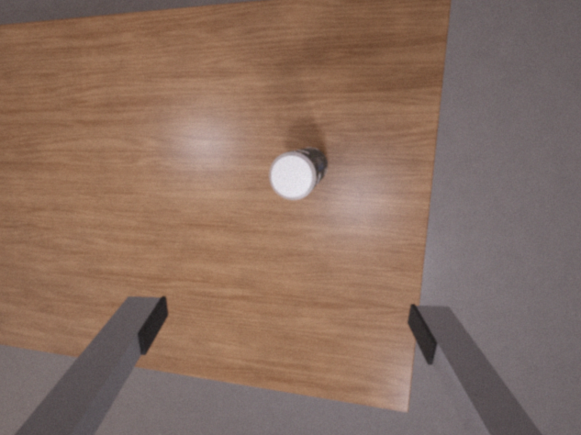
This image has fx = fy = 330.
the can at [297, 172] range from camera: 35.4 centimeters
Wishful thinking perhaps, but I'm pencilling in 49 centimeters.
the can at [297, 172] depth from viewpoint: 35.4 centimeters
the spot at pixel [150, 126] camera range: 52.3 centimeters
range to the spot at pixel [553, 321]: 131.3 centimeters
